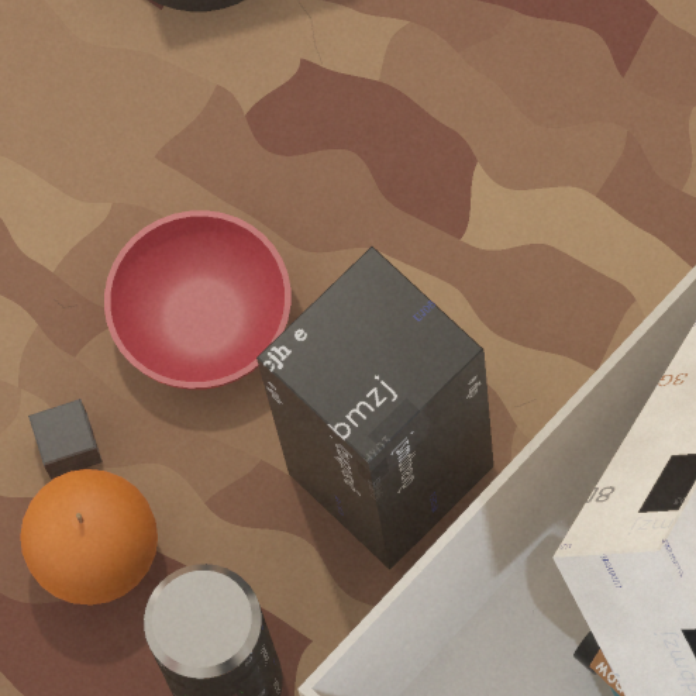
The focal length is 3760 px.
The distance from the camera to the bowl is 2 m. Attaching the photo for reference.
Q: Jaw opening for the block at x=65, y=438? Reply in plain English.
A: The block at x=65, y=438 has a width of 0.03 m.
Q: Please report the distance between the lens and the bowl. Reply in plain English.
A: The bowl is at a depth of 2 m.
